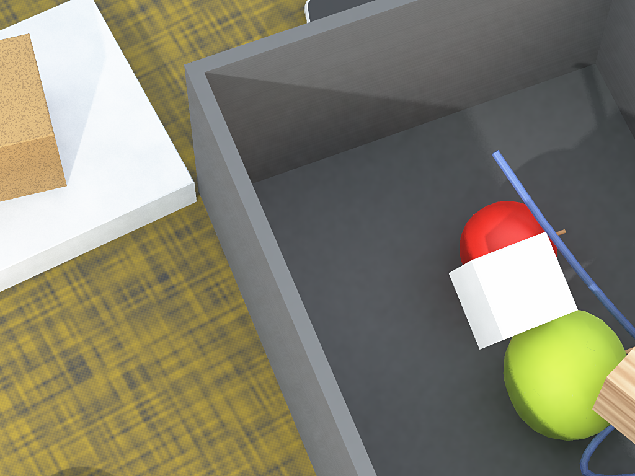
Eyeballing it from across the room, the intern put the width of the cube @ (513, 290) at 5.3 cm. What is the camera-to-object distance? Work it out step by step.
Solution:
Real size ≈ 6.6 cm
Edge pixels: (463, 309), (561, 270)
Size in pixels = √((561 - 463)² + (309 - 270)²) = 105 px
Focal length ≈ 1980 px
Depth = focal length · real size / size in pixels = 1980 · 6.6 / 105 = 124.5 cm
